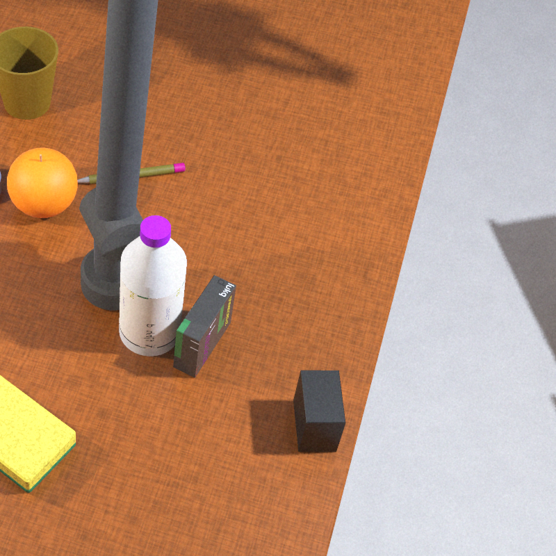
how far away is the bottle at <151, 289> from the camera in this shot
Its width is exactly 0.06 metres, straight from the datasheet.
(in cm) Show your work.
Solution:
Physical span = 6.0 cm (as stated)
Edge pixels: (120, 284), (184, 287)
Apparent span = √((184 − 120)² + (287 − 284)²) = 64 px
Focal length ≈ 1230 px
Depth = focal length × physical span / apparent span = 1230 × 6.0 / 64 = 115.3 cm
